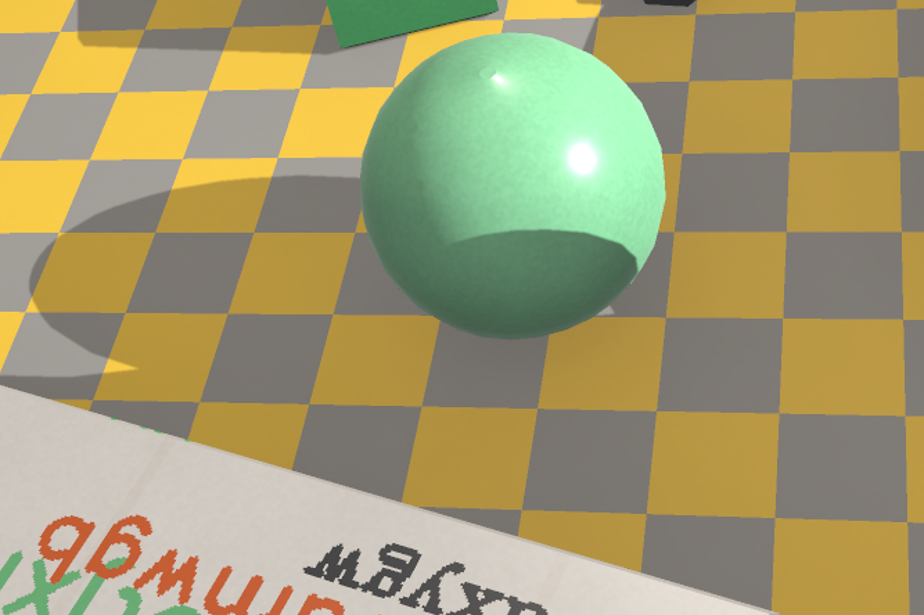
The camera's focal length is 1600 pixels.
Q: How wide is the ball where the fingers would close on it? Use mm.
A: 40
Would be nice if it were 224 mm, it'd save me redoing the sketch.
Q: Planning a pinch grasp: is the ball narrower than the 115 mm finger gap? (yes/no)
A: yes
